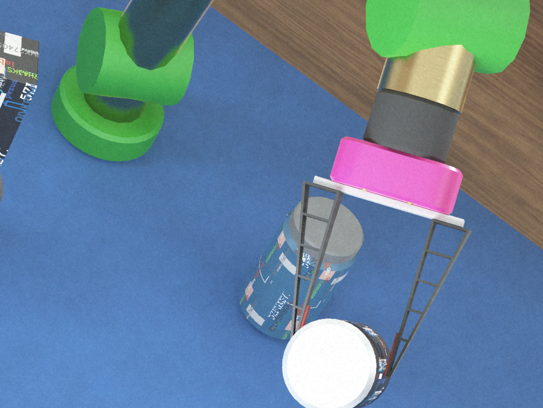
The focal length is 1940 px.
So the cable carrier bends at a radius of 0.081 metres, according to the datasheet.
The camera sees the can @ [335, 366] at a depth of 1.34 metres.
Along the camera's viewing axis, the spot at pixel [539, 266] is 2.06 metres out.
